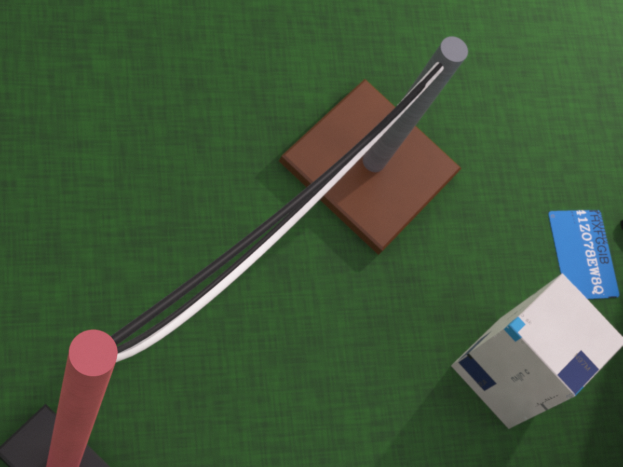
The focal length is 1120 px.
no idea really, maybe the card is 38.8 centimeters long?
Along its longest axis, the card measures 8.5 centimeters.
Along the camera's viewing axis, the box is 84.5 centimeters out.
